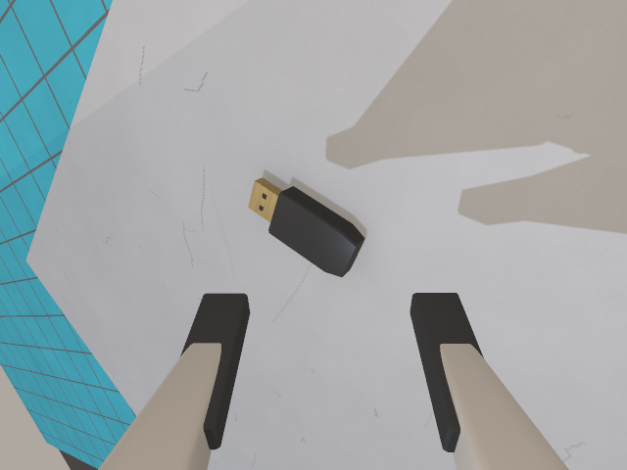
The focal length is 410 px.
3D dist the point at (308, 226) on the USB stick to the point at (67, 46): 15 centimetres
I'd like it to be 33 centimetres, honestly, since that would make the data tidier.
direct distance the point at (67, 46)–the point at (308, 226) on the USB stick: 15 centimetres
